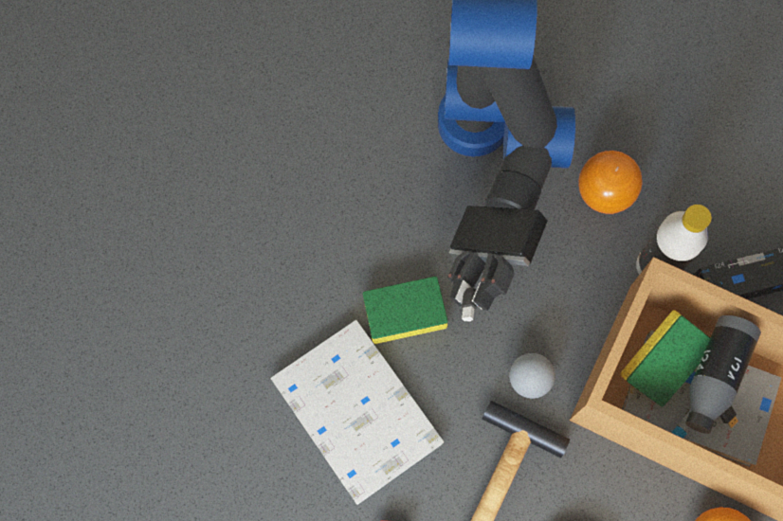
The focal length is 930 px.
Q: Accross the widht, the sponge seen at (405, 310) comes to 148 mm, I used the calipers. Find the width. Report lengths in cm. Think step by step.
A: Actual size = 14.8 cm, as given
No estimate is needed, so the answer is 14.8 cm.
